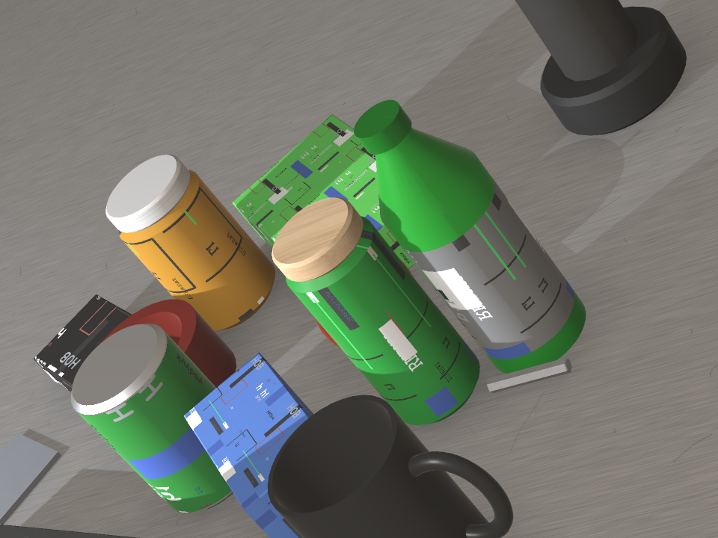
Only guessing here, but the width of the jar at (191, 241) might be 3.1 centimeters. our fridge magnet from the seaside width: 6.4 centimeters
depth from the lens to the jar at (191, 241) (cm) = 127.5
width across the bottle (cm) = 6.4
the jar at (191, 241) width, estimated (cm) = 6.9
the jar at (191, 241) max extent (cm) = 13.3
